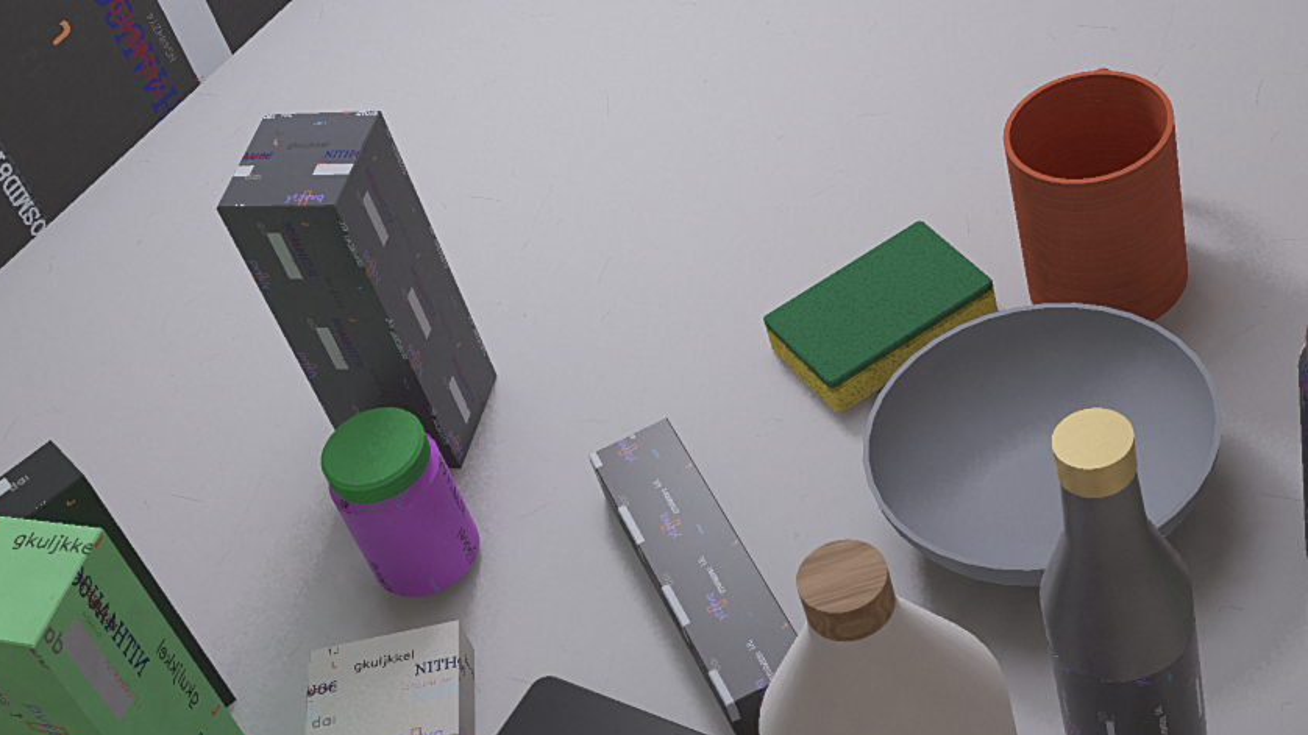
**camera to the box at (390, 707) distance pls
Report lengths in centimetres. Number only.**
110.3

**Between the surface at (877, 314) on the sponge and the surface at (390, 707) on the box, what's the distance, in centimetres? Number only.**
33.8

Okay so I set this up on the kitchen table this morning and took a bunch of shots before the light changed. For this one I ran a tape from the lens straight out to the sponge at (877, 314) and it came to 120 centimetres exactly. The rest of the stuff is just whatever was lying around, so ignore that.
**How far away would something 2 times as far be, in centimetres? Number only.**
240

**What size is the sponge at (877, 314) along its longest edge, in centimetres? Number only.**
11.3

